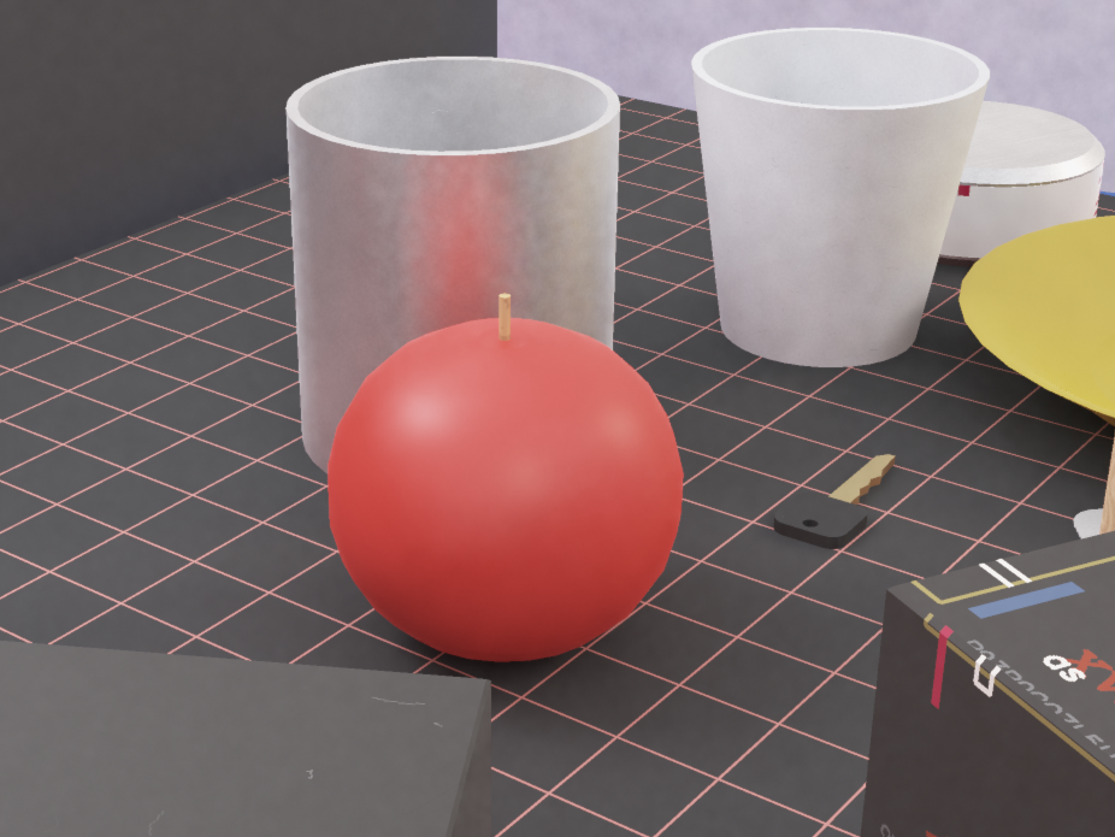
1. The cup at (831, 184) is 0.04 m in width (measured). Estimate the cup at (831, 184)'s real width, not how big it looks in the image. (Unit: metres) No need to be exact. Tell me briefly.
For the cup at (831, 184), the width is 0.04 m.
